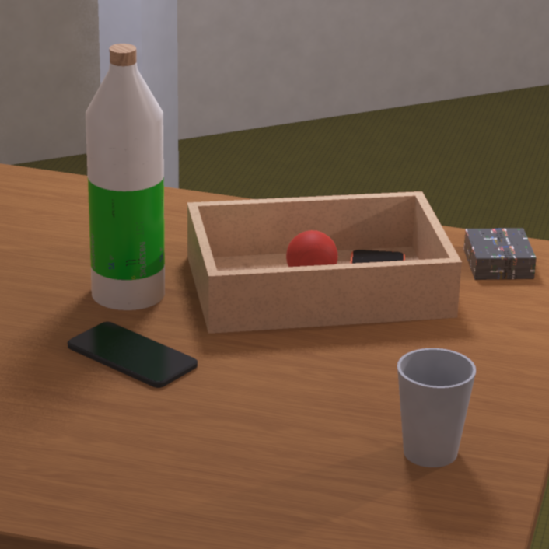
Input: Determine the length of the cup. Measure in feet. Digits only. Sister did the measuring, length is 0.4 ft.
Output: 0.4
